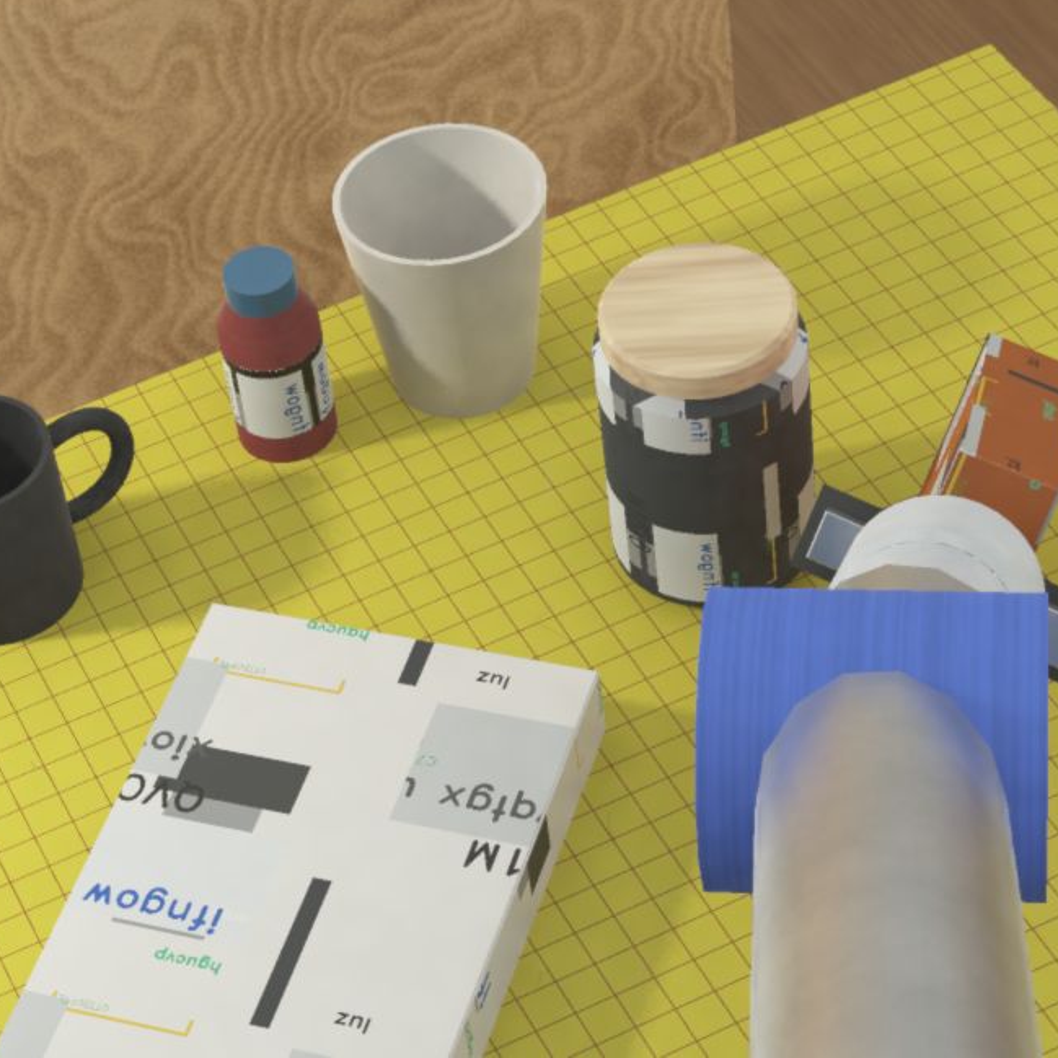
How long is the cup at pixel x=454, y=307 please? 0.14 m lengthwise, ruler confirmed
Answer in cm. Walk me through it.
Actual size ≈ 14.0 cm (from the question)
No estimate is needed, so the answer is 14.0 cm.
